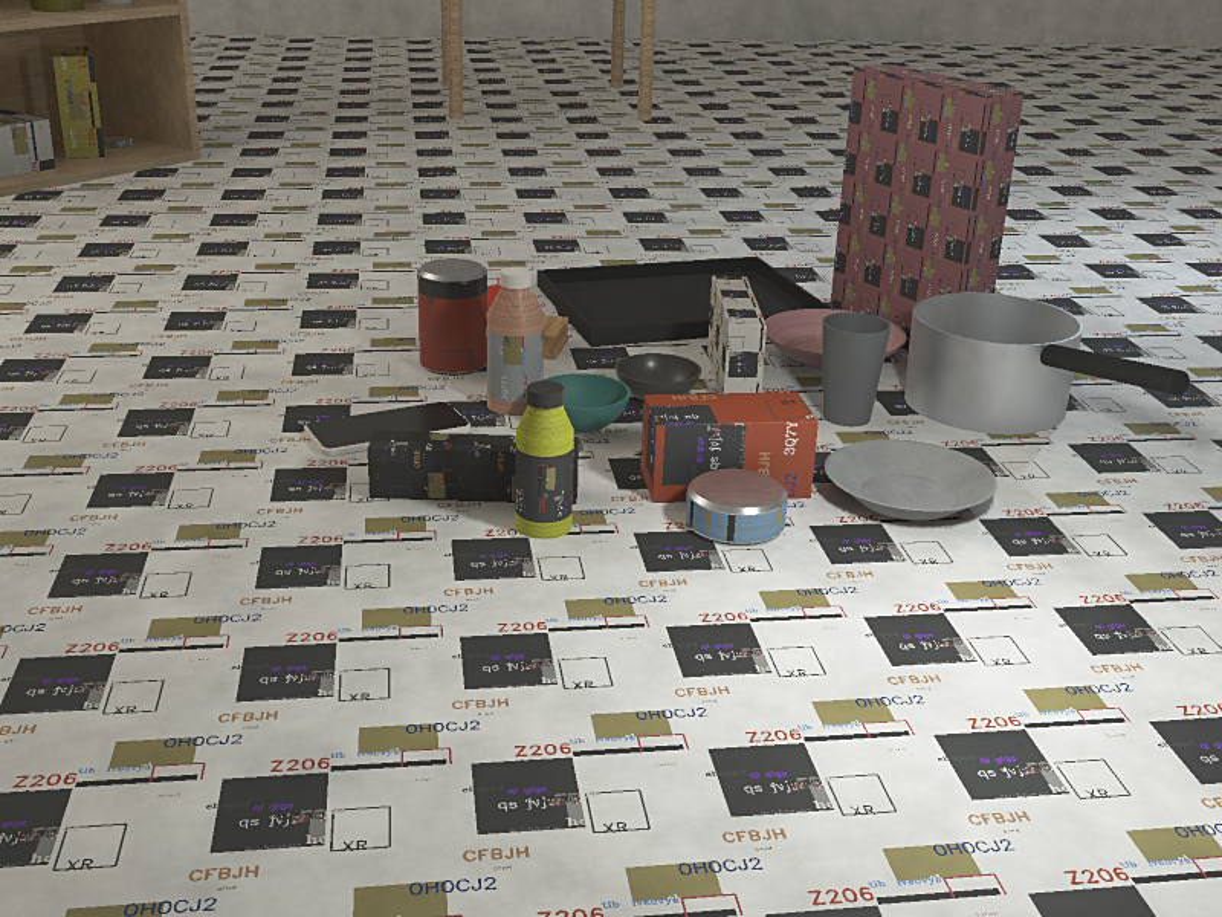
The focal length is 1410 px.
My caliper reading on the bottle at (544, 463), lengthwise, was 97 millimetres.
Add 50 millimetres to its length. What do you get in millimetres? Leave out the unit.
147
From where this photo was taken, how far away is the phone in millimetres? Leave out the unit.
993
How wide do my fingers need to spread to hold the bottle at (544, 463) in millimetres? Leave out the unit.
33
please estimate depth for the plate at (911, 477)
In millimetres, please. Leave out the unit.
949
